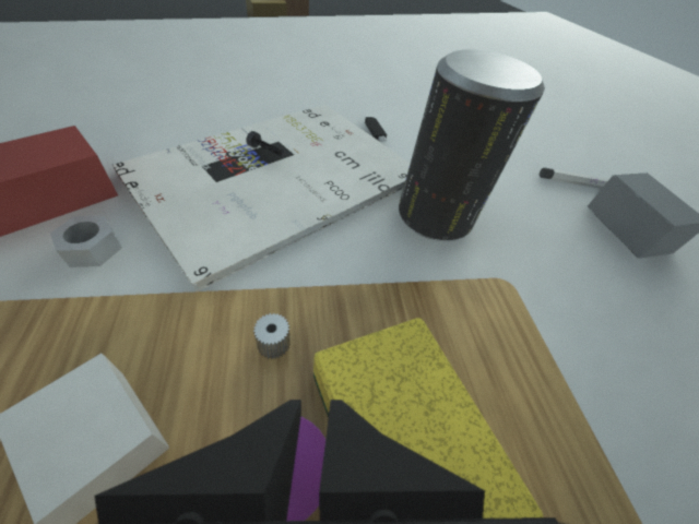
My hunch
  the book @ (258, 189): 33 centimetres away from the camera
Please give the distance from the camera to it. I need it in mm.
285
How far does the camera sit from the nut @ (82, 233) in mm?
238
